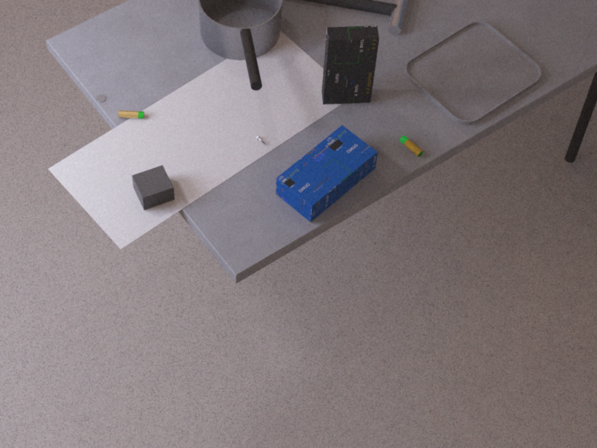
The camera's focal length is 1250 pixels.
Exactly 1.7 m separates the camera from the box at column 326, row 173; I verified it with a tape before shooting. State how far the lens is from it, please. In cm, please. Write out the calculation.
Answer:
Distance from the camera = 170.0 cm, as given
No estimate is needed, so the answer is 170.0 cm.
